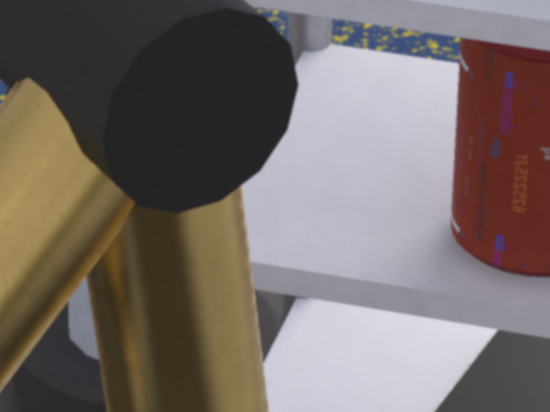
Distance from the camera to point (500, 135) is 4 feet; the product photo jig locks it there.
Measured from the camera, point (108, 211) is 3 feet away.
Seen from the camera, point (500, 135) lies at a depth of 4 feet.
